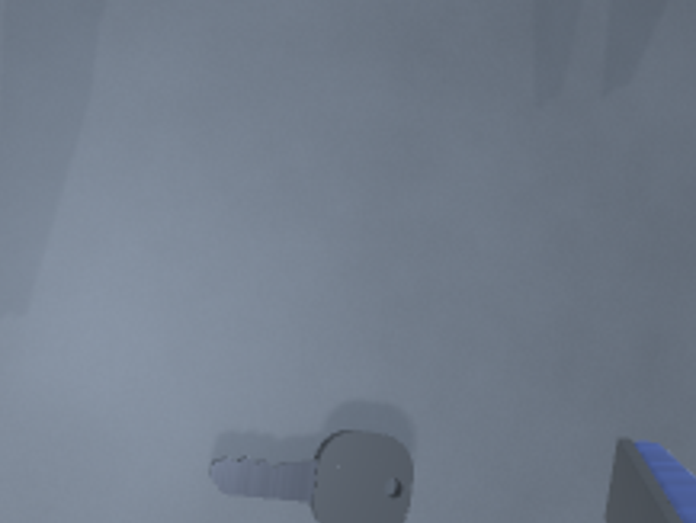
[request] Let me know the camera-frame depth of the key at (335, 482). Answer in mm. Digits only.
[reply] 180
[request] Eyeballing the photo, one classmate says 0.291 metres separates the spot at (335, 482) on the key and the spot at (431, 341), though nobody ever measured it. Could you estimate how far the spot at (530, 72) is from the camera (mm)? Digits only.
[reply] 203
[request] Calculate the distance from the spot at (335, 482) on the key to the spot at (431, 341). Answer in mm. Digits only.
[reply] 36
